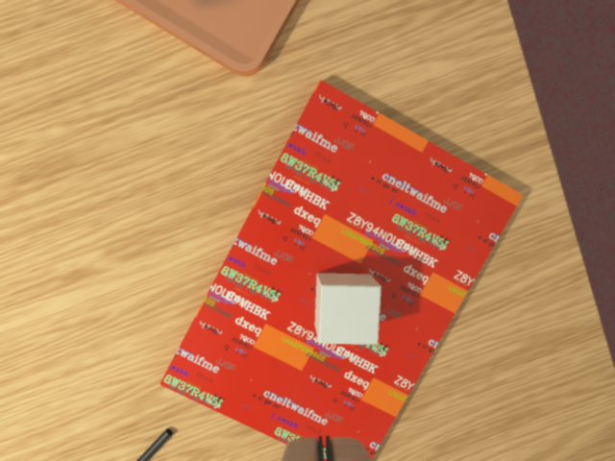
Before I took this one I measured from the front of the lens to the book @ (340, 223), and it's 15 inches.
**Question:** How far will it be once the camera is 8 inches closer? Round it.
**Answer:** 7 inches.

